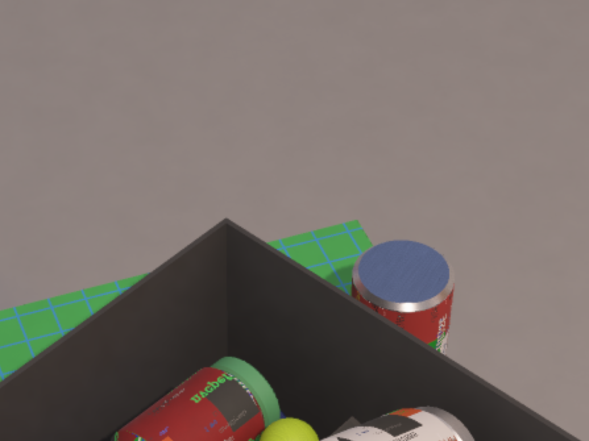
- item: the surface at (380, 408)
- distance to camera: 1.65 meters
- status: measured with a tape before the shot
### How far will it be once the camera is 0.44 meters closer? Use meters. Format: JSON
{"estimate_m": 1.21}

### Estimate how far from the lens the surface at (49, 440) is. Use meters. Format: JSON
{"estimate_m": 1.61}

